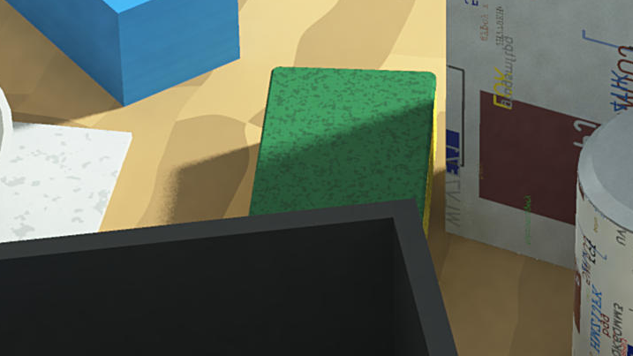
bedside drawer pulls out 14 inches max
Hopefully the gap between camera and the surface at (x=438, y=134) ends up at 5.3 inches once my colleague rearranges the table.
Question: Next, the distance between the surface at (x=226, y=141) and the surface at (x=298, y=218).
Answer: 6.3 inches

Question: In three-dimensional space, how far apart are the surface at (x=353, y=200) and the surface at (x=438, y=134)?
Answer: 3.5 inches

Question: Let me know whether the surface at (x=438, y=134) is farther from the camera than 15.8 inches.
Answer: yes

